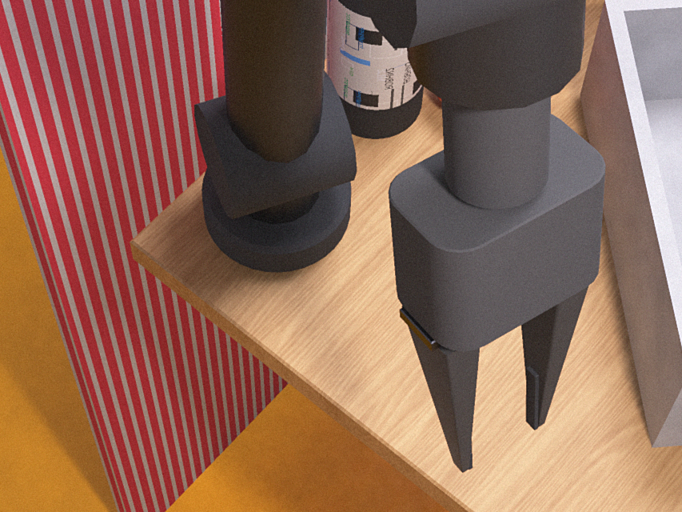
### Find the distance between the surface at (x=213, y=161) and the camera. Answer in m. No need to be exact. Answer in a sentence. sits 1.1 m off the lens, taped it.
The surface at (x=213, y=161) has a depth from the camera of 1.1 m.

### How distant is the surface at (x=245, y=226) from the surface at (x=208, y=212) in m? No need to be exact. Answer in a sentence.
The Euclidean distance from the surface at (x=208, y=212) to the surface at (x=245, y=226) measures 0.03 m.

